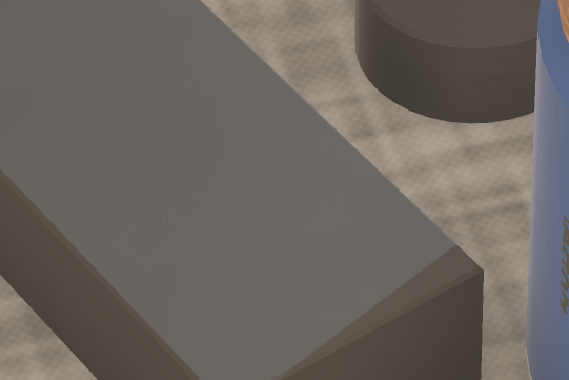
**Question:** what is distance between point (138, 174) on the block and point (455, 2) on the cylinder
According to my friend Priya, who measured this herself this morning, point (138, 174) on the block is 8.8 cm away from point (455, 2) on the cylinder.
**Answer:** 8.8 cm.

